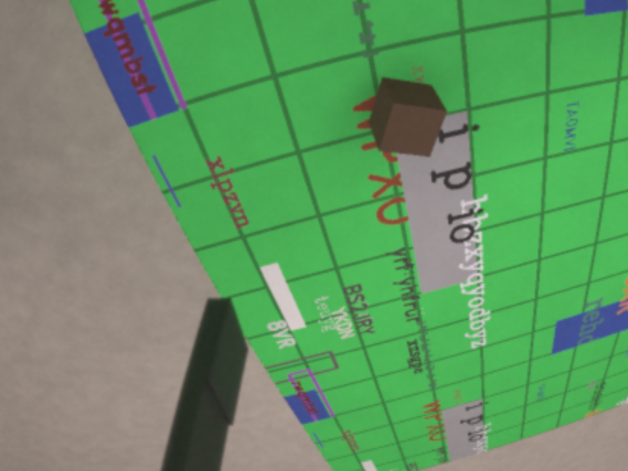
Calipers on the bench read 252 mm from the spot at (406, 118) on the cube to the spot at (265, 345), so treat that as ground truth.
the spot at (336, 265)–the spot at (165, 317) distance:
1294 mm.
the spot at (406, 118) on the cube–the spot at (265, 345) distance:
252 mm.
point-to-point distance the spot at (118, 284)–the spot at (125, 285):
22 mm.
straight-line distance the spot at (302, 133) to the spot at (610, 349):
461 mm.
